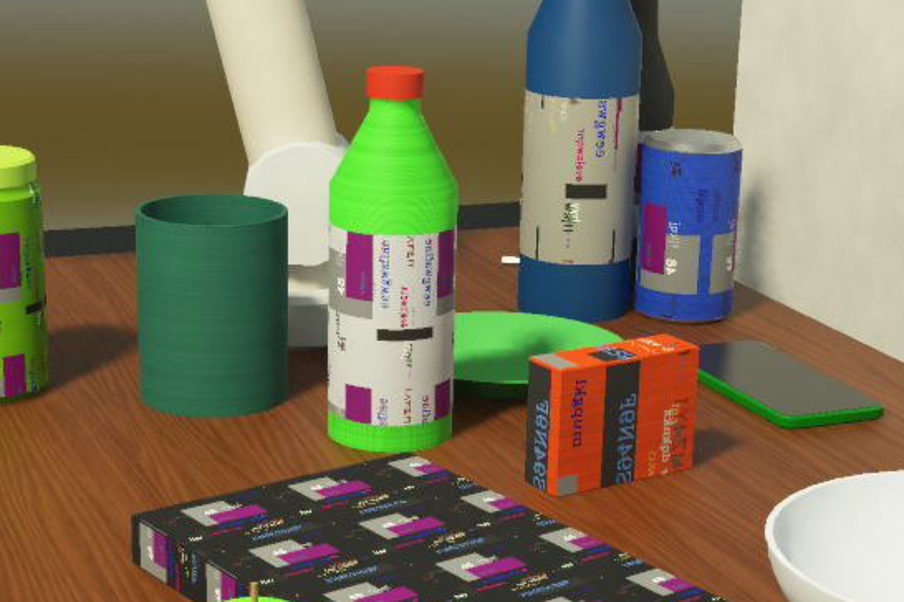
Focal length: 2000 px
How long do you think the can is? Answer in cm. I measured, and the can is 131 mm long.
13.1 cm.
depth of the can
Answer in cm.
133.6 cm.
